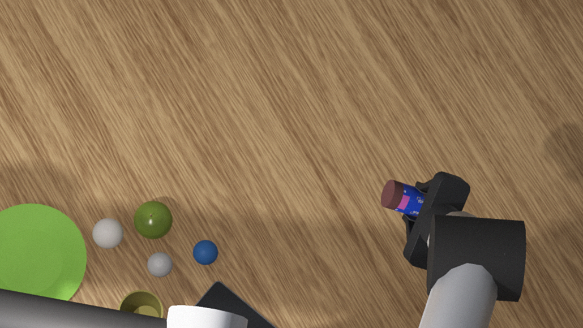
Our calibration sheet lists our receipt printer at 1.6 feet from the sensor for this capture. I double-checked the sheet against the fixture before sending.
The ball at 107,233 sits 7.8 feet from the camera.
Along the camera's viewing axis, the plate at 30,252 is 7.9 feet out.
